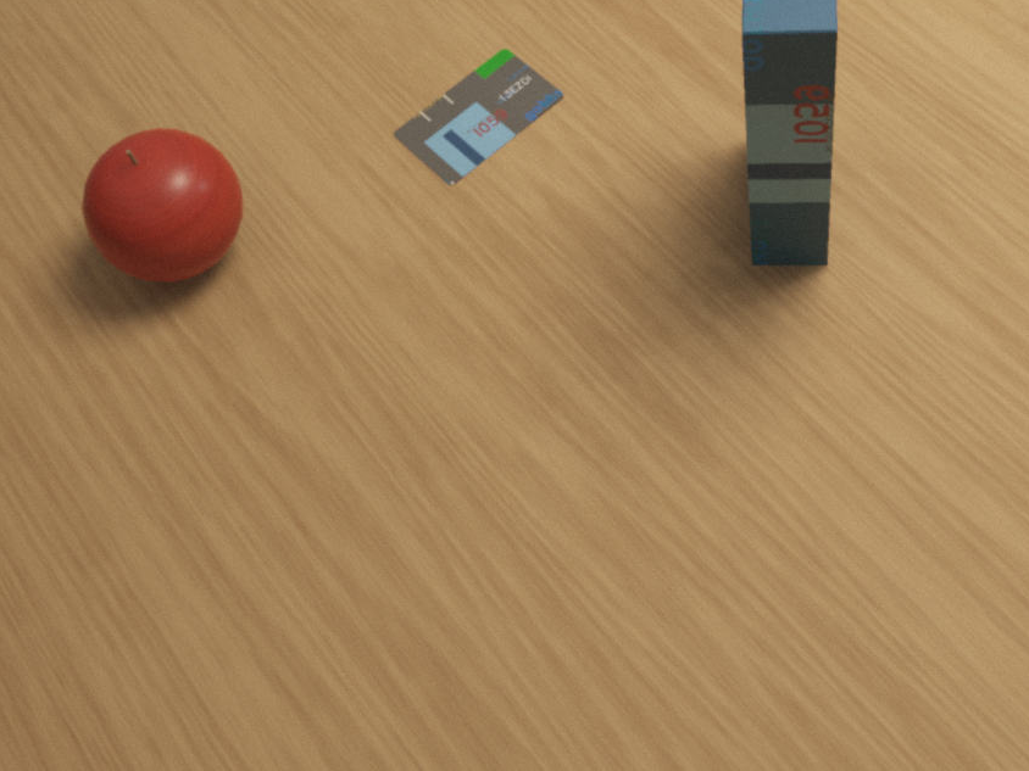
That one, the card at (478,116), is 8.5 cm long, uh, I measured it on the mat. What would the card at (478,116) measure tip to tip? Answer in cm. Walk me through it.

Actual size: about 8.5 cm (from the question)
So the length is 8.5 cm.
